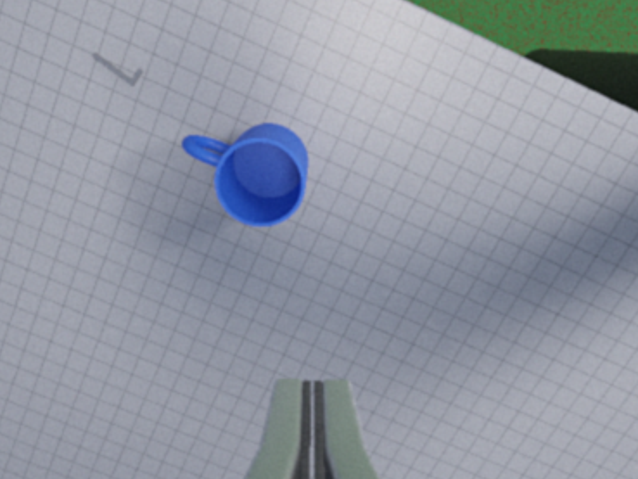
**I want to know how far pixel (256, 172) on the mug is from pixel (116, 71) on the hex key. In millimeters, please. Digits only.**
147

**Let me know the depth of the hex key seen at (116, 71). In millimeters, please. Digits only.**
474

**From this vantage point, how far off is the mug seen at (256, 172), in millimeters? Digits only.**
503

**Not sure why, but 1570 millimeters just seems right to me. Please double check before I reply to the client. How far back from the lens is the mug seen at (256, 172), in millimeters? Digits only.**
503

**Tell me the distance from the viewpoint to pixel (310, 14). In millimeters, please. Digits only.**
462

